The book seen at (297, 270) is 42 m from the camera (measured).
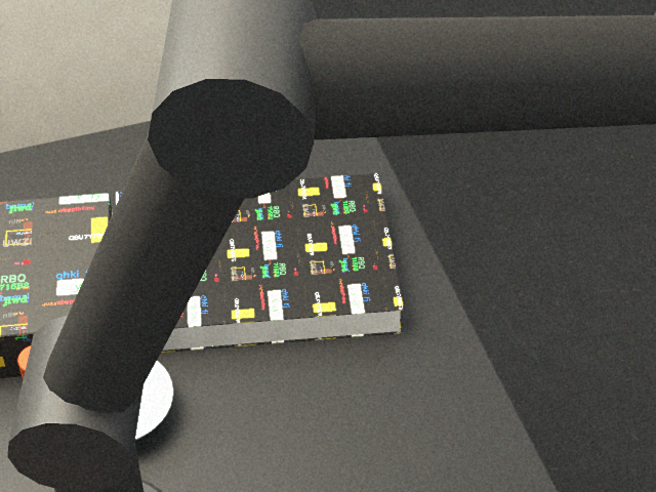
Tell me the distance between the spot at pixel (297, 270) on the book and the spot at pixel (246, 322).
~2.6 in
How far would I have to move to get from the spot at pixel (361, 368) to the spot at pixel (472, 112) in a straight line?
~17.4 in
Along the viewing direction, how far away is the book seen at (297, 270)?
About 41.6 in, going by the photo. Is 42 m a typo?
